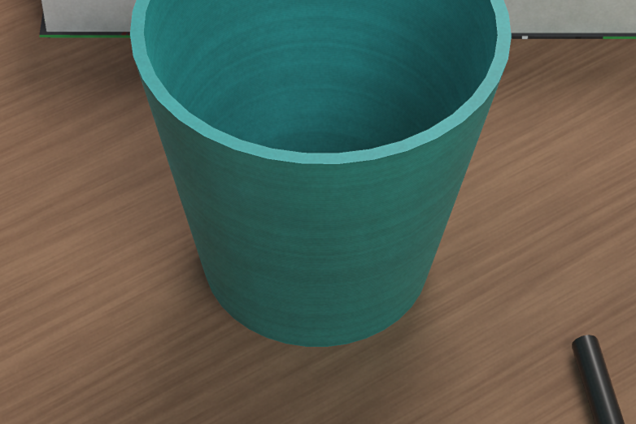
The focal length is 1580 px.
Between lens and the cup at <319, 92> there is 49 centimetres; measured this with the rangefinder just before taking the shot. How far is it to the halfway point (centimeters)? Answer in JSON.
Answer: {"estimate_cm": 24.5}
